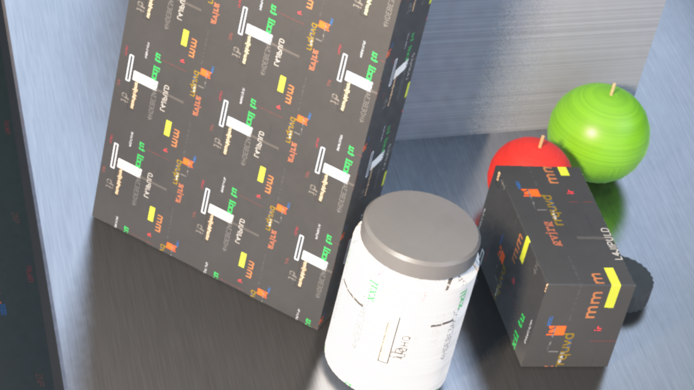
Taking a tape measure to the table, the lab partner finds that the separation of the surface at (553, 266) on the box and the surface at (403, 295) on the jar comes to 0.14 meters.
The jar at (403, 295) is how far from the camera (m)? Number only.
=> 1.55
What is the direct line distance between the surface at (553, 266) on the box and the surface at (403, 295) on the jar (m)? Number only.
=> 0.14
